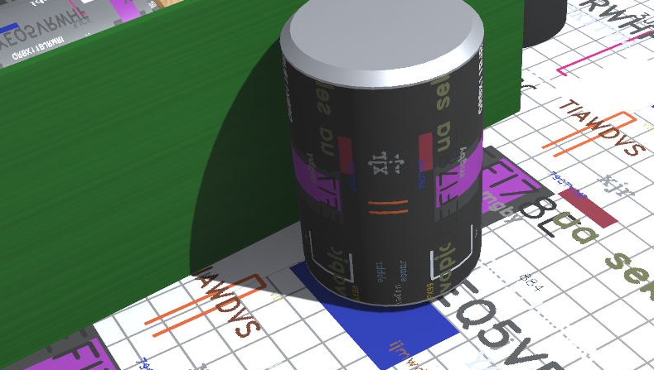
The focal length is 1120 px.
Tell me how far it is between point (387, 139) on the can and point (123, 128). 0.099 metres.
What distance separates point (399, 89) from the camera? 0.377 metres.
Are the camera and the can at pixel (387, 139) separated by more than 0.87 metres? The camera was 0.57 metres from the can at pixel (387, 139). No.
